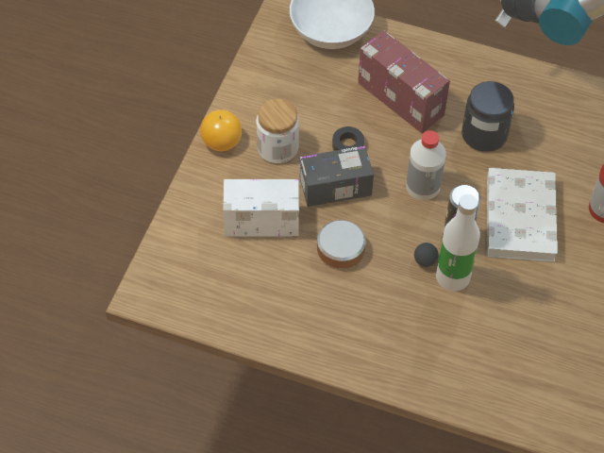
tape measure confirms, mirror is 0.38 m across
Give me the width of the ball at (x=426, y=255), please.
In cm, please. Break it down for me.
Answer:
Distance ≈ 230.8 cm
Edges: (414, 254), (438, 254)
Size in the image = 438 - 414 = 24 px
Focal length ≈ 1330 px
True size = distance * size in the image / focal length = 230.8 * 24 / 1330 = 4.2 cm
